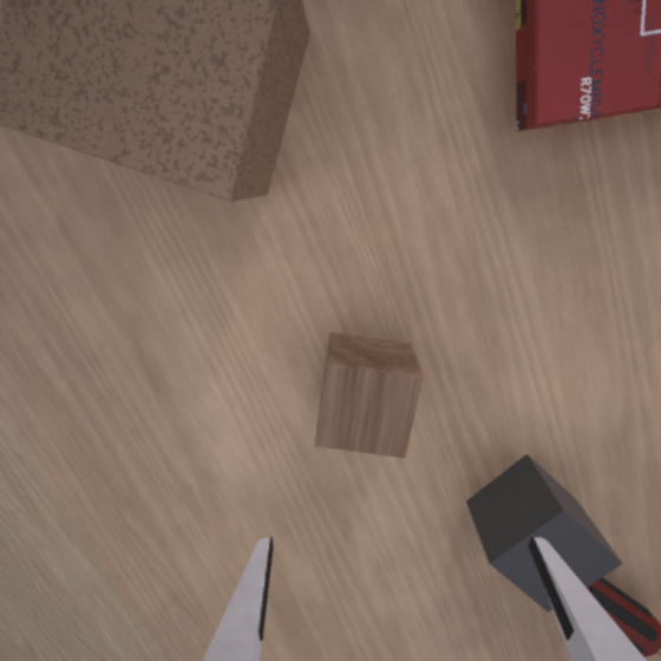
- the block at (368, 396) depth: 18 centimetres
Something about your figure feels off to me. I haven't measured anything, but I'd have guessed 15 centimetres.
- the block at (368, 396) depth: 18 centimetres
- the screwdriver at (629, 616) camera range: 23.5 centimetres
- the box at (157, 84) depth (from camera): 12.2 centimetres
